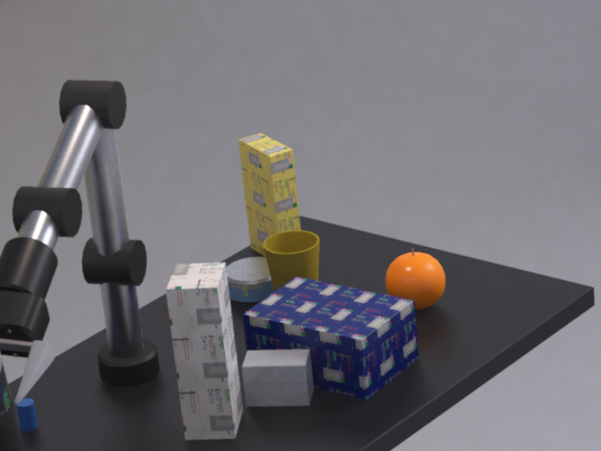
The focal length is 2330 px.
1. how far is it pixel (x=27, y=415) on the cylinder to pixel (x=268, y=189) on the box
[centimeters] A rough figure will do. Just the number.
54
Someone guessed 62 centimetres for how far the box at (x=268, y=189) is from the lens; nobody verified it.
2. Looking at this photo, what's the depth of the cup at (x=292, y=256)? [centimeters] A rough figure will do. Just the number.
309
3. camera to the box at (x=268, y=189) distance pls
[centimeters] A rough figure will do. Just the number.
325
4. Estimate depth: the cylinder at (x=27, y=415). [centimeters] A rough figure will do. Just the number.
290
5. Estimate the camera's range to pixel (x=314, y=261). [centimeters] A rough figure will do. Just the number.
312
